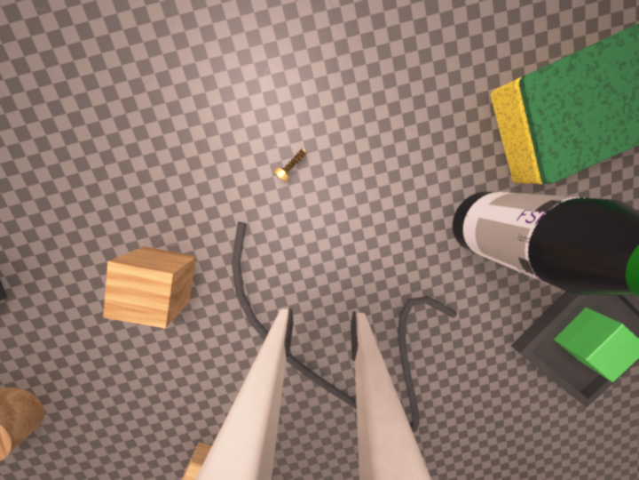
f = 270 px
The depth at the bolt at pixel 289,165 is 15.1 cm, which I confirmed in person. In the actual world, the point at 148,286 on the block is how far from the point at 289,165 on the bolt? 9.7 cm
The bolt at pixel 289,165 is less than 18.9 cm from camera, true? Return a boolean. True
